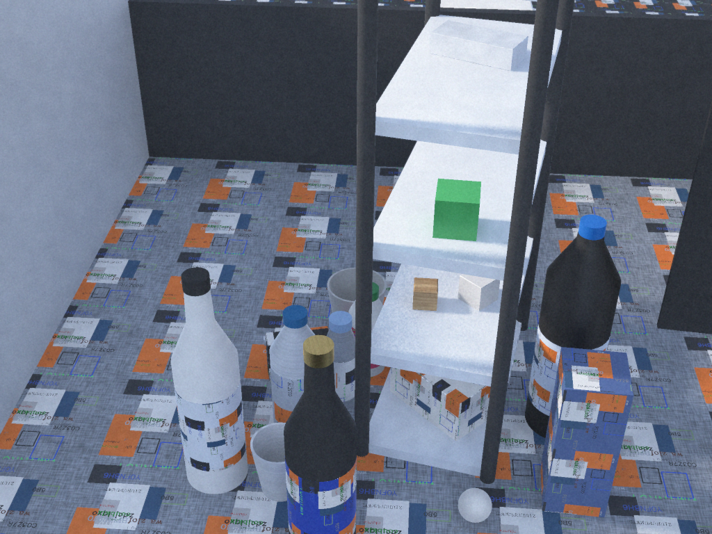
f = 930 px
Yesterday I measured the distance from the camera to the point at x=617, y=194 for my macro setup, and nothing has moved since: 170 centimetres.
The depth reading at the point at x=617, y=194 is 170 centimetres.
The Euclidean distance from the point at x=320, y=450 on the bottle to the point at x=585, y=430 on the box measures 30.1 centimetres.
